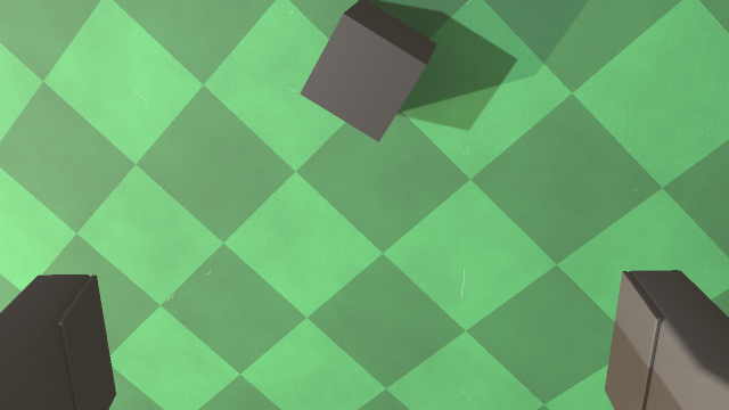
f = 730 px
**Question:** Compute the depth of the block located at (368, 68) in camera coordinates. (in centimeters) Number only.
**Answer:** 23.4

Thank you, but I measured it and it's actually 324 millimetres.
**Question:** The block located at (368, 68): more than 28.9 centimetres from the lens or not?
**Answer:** yes

